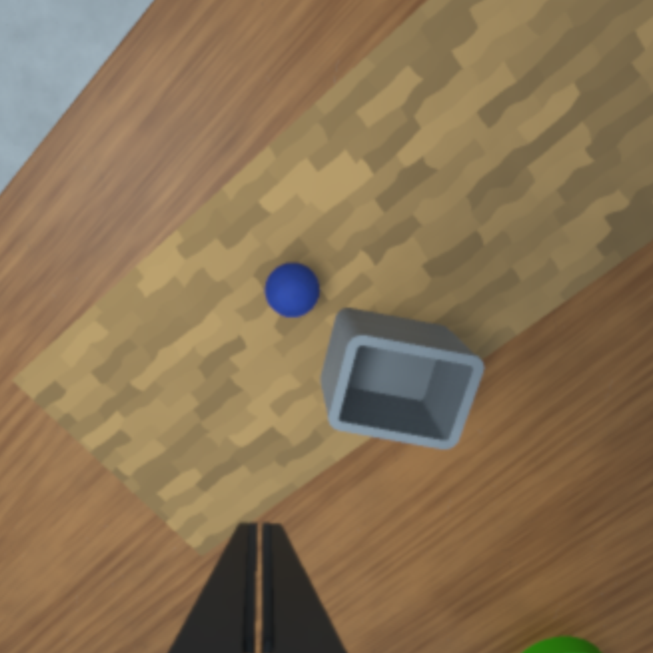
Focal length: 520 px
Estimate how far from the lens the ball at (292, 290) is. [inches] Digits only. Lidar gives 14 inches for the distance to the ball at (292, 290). 14
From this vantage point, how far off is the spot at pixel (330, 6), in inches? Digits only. 14
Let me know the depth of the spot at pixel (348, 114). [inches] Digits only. 14
